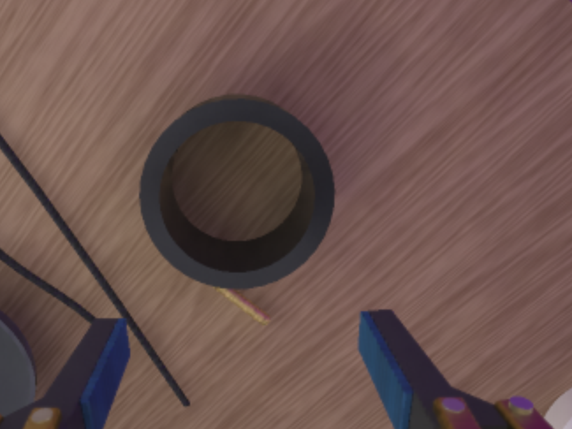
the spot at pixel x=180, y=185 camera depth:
10.6 inches.
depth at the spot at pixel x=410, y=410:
4.6 inches.
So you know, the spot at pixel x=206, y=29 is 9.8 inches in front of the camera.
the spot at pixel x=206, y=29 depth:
9.8 inches.
